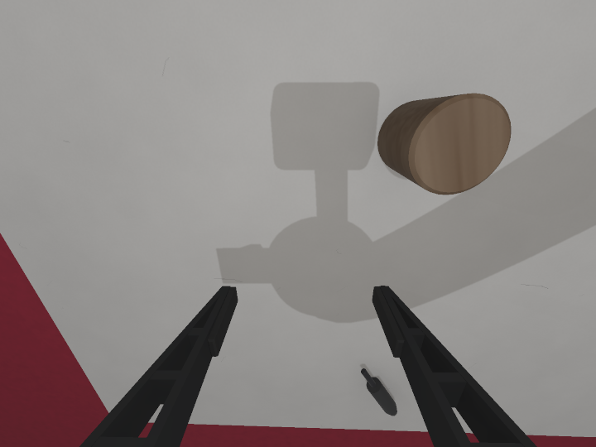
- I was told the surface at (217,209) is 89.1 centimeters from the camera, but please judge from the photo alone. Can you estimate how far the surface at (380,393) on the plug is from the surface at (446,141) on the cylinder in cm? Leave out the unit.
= 17.4
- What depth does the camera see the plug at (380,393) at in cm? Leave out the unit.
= 16.5
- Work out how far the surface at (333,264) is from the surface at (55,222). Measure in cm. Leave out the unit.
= 15.2
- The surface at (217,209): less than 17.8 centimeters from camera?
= Yes.
